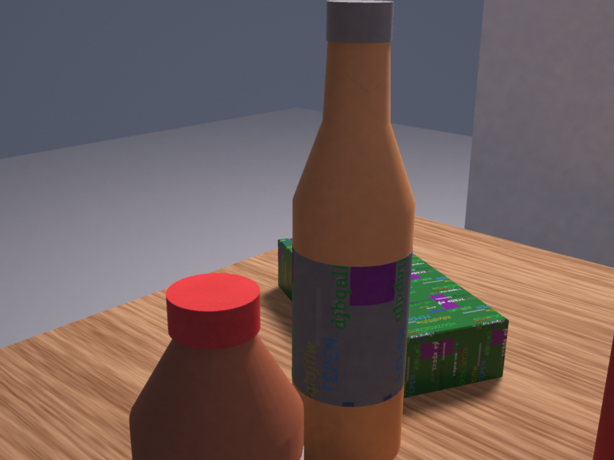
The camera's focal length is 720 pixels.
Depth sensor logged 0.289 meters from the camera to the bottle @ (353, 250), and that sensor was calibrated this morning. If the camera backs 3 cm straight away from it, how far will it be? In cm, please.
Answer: 31.9 cm
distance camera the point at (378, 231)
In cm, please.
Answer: about 28.8 cm
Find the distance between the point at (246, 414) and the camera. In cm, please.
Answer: about 19.6 cm
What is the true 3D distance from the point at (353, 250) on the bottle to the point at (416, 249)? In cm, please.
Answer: about 31.3 cm
